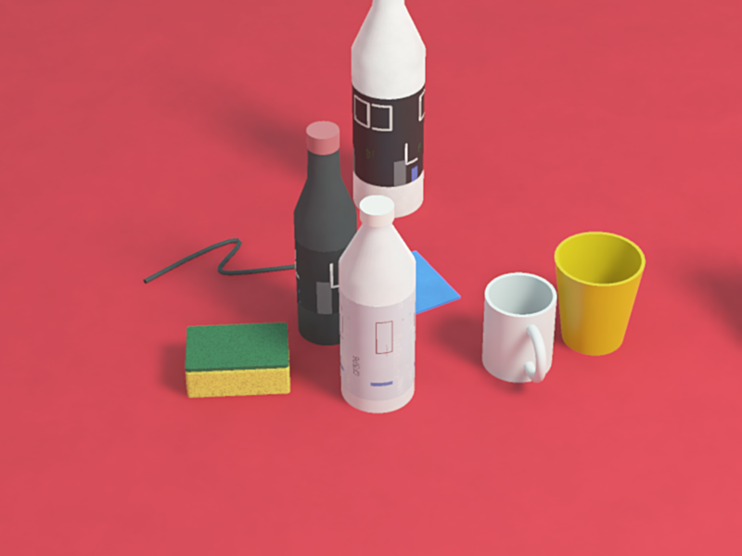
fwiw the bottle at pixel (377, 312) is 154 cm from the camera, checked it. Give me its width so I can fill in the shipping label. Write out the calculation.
Distance = 154.0 cm (from the question)
Edges: (339, 304), (415, 304)
Size in the image = 415 - 339 = 76 px
Focal length ~ 1710 px
Real size = distance * size in the image / focal length = 154.0 * 76 / 1710 = 6.8 cm
